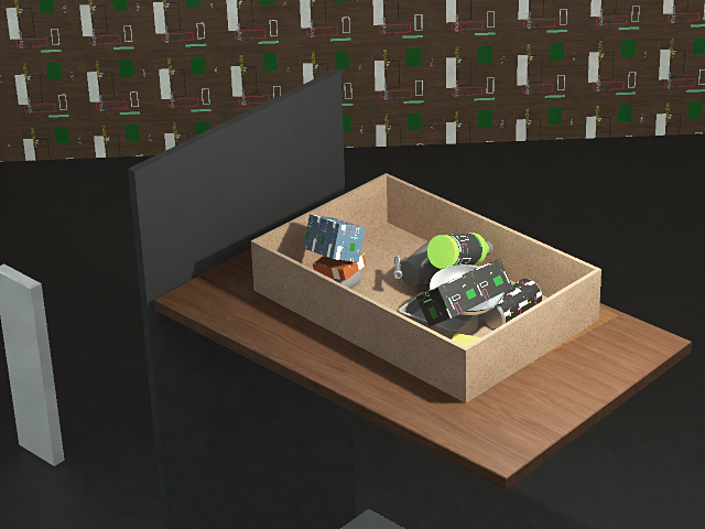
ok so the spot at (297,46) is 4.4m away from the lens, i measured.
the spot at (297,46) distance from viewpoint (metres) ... 4.4
